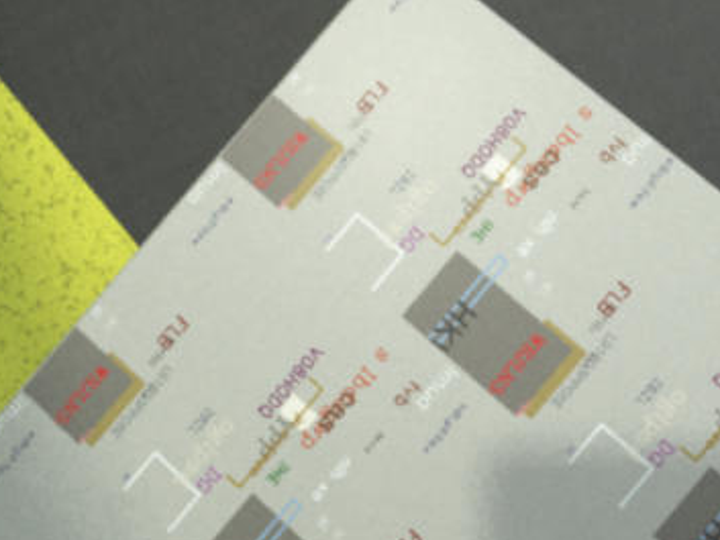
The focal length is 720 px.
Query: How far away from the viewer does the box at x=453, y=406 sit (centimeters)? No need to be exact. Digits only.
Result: 13
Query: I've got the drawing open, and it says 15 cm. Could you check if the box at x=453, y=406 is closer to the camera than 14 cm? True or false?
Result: False
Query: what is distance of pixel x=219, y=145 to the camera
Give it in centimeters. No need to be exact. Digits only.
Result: 20
